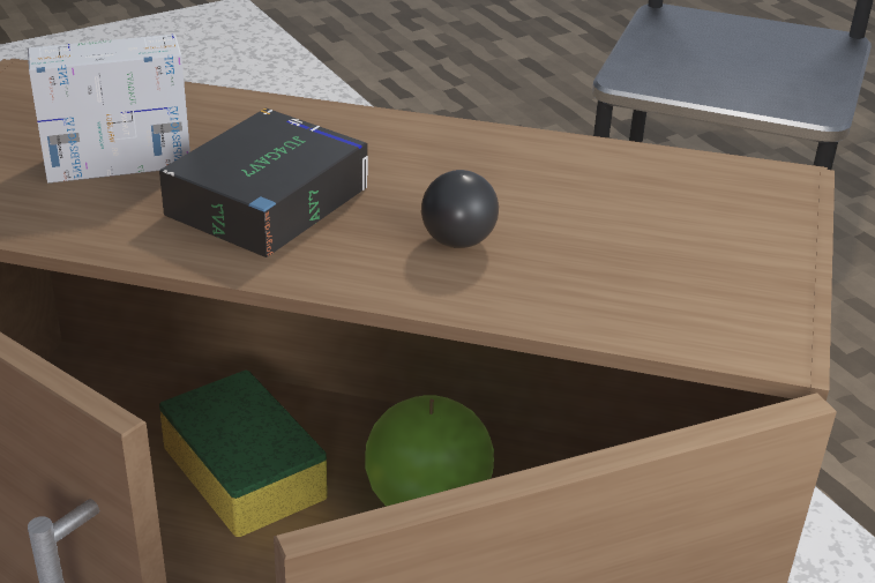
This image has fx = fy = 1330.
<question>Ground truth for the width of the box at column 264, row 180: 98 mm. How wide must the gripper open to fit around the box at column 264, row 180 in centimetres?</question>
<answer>9.8 centimetres</answer>
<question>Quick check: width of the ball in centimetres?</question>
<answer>3.8 centimetres</answer>
